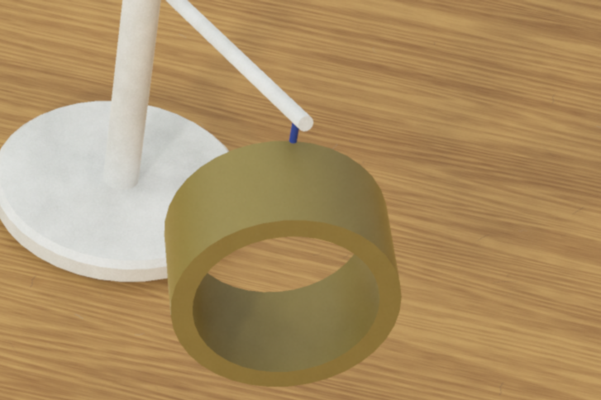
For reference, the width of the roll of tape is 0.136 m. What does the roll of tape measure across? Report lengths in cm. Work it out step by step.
Actual span: about 13.6 cm, as given
Answer: 13.6 cm
